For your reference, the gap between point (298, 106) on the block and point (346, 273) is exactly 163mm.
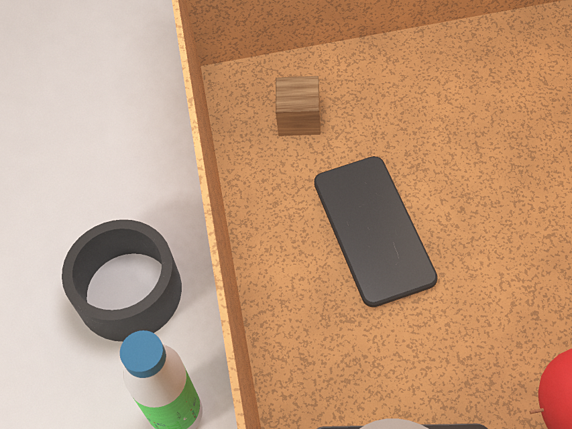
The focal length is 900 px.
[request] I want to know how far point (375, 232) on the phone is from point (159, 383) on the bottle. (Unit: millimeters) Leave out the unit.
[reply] 256
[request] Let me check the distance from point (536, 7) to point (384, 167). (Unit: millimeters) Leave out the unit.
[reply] 254
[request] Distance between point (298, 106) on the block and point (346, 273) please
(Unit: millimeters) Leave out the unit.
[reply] 163
